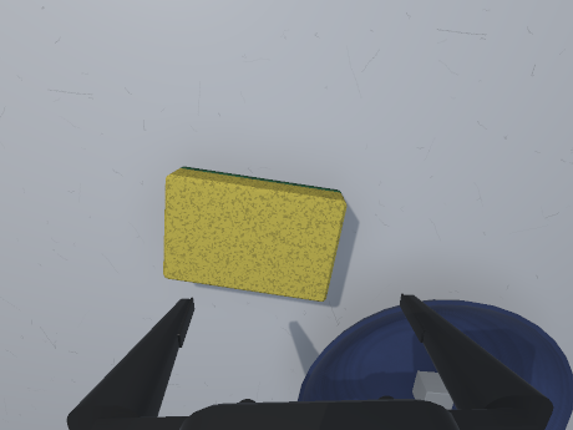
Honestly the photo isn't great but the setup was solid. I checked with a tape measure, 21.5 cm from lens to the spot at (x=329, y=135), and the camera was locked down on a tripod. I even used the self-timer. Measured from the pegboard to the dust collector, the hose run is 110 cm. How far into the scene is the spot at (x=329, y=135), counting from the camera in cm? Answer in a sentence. The distance from the camera to the spot at (x=329, y=135) is 21.5 cm.
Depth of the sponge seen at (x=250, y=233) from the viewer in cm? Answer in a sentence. Seen from the camera, the sponge seen at (x=250, y=233) lies at a depth of 20.7 cm.
